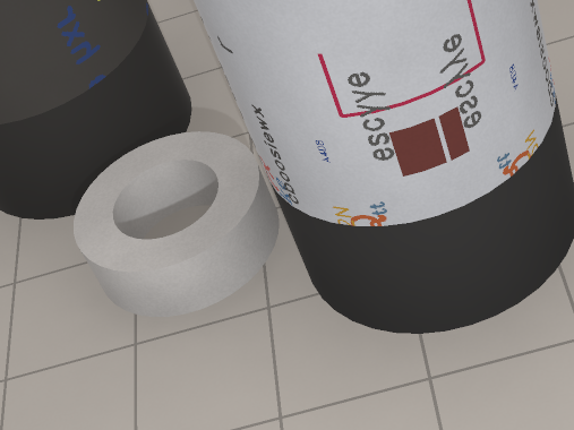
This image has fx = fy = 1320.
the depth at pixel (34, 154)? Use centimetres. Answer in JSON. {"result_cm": 39.6}
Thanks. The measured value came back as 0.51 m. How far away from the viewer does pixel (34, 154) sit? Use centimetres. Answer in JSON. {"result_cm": 51}
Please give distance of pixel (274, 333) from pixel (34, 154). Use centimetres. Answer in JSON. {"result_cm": 12.7}
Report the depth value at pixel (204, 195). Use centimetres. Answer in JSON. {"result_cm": 50.8}
